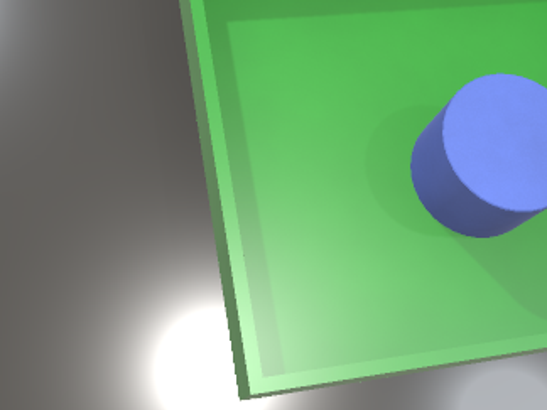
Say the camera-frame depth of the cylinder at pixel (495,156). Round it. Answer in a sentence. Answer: The camera is separated from the cylinder at pixel (495,156) by 34 cm.
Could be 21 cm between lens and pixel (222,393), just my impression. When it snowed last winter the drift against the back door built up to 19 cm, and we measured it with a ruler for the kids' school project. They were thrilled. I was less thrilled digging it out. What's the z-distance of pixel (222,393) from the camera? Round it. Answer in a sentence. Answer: The depth of pixel (222,393) is 34 cm.
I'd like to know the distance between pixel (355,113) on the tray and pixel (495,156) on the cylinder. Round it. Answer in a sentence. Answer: The segment joining pixel (355,113) on the tray and pixel (495,156) on the cylinder has a length of 7 cm.
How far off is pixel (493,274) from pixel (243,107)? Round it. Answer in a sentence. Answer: A straight line from pixel (243,107) to pixel (493,274) would be 13 cm long.
